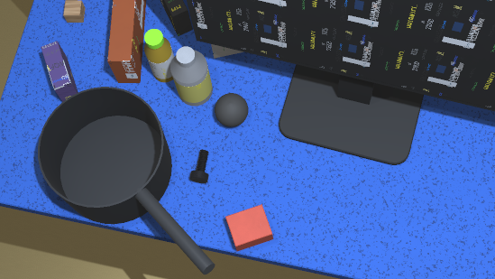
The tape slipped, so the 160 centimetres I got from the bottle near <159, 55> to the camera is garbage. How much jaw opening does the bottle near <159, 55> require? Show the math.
Distance from the camera ≈ 135.0 cm
Endpoints: (148, 59), (172, 51)
Size in pixels = √((172 - 148)² + (59 - 51)²) = 25 px
Focal length ≈ 820 px
Real size = distance from the camera · size in pixels / focal length = 135.0 · 25 / 820 = 4.1 cm
